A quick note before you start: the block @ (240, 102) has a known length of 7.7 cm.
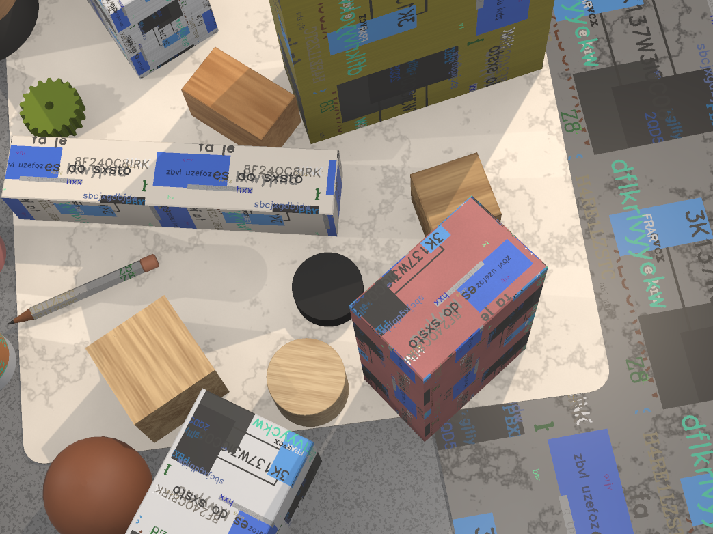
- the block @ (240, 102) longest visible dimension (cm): 7.7
